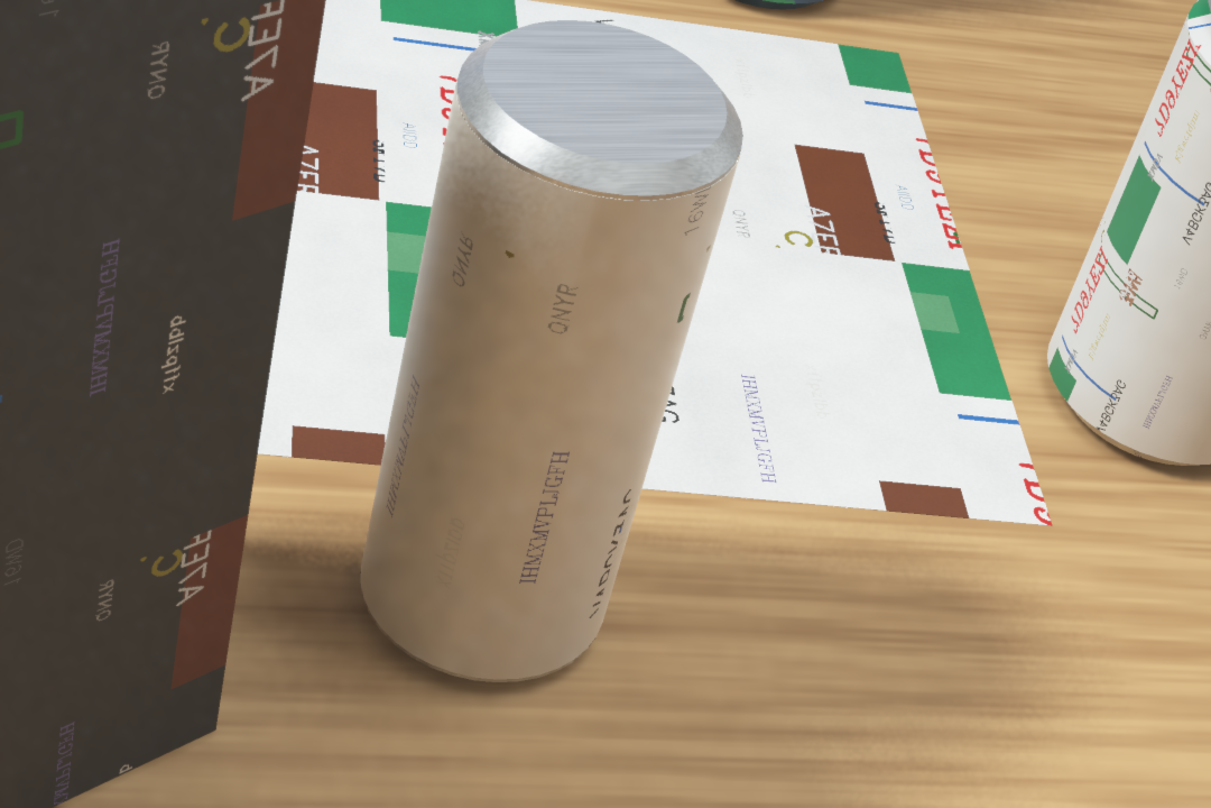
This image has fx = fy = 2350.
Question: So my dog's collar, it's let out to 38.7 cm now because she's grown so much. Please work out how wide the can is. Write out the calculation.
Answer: Depth: about 44.9 cm
Edge pixels: (408, 325), (674, 379)
Size in the image = sqrt((674 - 408)^2 + (379 - 325)^2) = 271 px
True size = depth * size in the image / focal length = 44.9 * 271 / 2350 = 5.2 cm
